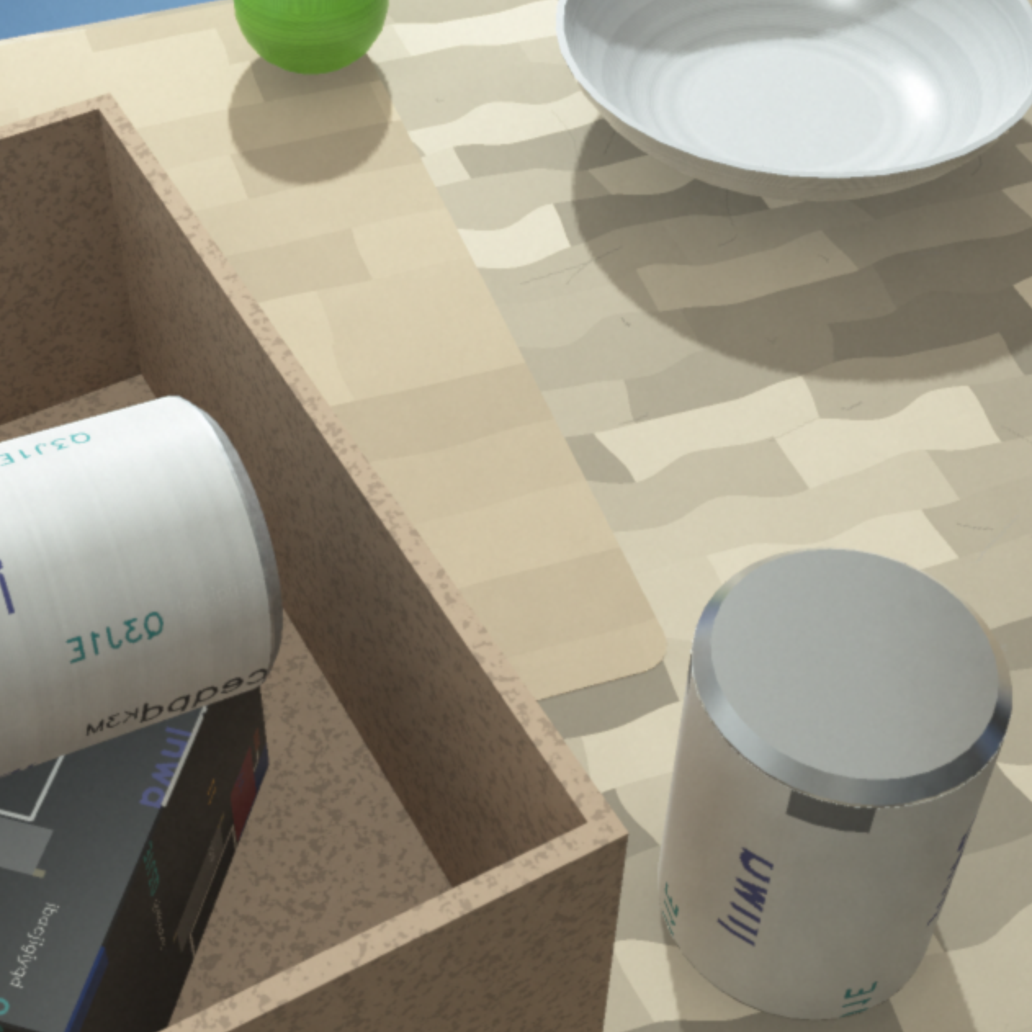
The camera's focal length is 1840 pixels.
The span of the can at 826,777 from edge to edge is 7 centimeters.
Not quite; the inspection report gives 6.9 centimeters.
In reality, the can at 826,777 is 6.9 centimeters wide.
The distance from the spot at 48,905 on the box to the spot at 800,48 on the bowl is 51.2 centimeters.
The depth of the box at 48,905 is 41.9 centimeters.
